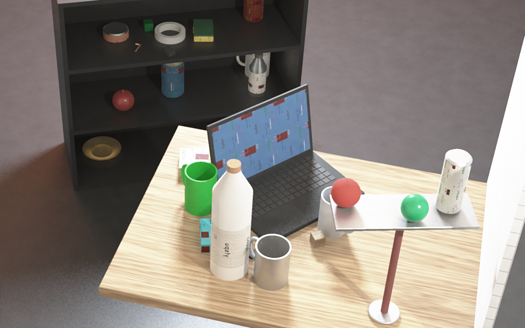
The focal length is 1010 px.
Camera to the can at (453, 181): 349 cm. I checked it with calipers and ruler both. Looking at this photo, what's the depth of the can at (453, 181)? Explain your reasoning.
Depth = 349.0 cm (from the question)
No estimate is needed, so the answer is 349.0 cm.
